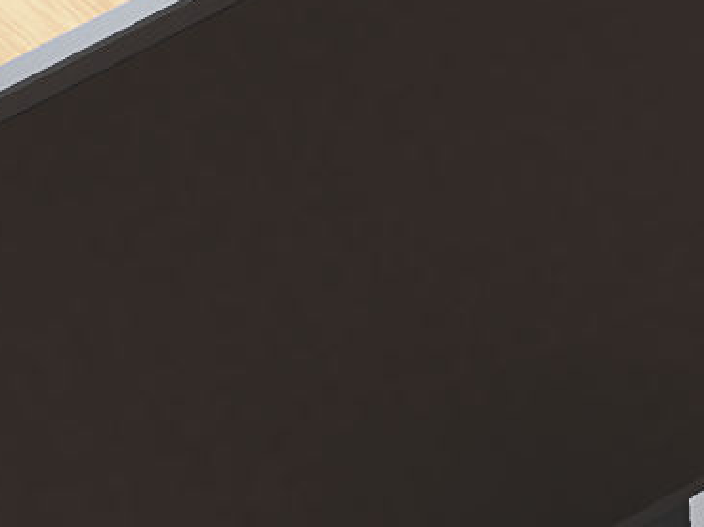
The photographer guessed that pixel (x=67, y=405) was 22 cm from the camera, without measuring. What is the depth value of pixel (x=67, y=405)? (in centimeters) Maybe 86.3 cm.
